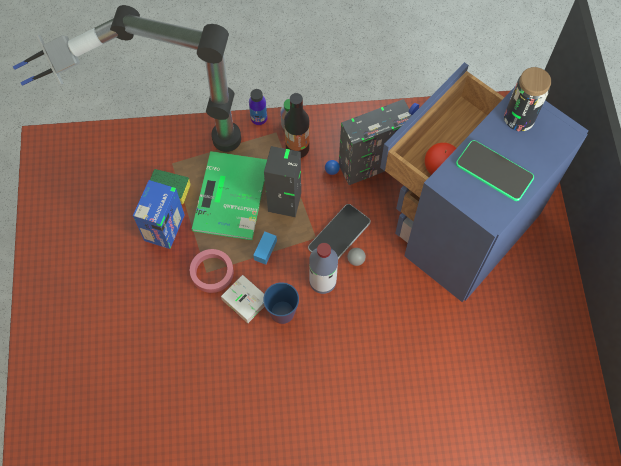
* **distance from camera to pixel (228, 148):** 2.1 meters
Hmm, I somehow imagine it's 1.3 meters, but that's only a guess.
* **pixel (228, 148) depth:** 2.1 meters
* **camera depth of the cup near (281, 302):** 2 meters
